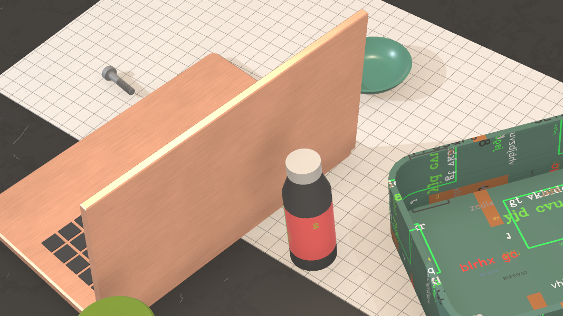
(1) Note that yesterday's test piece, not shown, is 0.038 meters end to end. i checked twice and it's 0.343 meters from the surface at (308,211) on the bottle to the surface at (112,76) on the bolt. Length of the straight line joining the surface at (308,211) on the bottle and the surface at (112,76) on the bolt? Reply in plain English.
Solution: Straight line: 0.343 meters.
